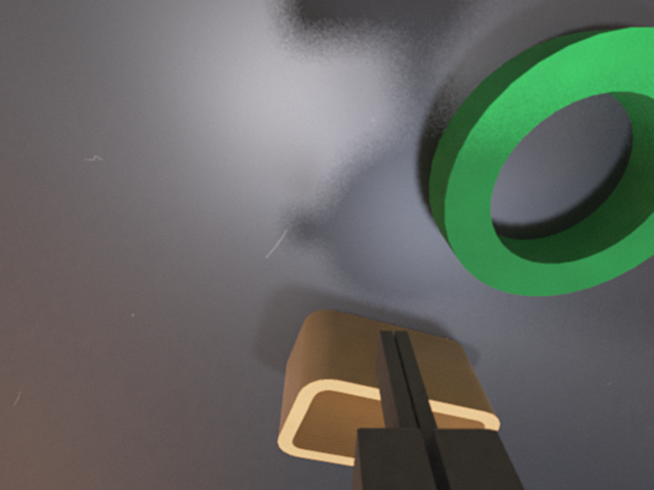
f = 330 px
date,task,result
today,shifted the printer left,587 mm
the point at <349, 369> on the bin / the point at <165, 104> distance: 151 mm
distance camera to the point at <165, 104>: 144 mm
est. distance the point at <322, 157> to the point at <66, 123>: 115 mm
